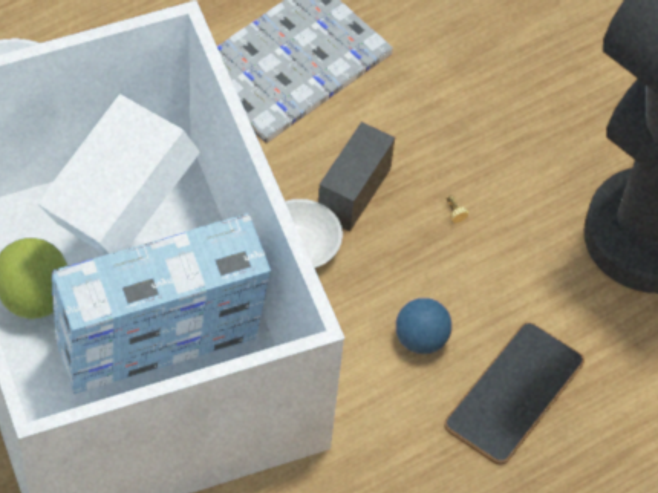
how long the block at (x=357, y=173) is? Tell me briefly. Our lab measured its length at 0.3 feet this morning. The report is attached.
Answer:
The longest visible dimension of the block at (x=357, y=173) is 0.3 feet.
